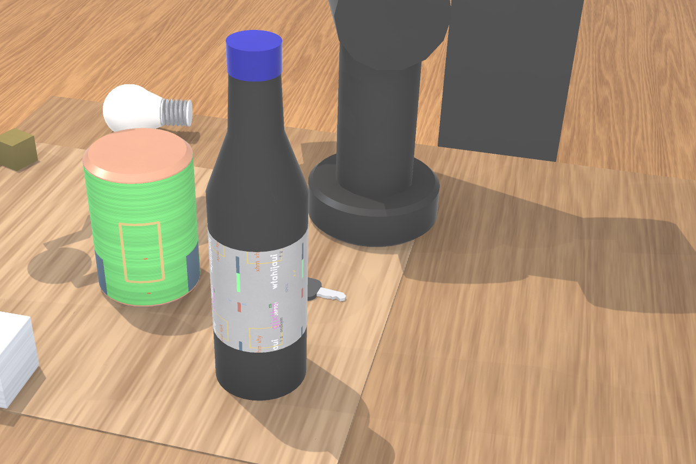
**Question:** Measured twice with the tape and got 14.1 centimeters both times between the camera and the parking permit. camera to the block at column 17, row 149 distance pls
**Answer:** 83.8 centimeters

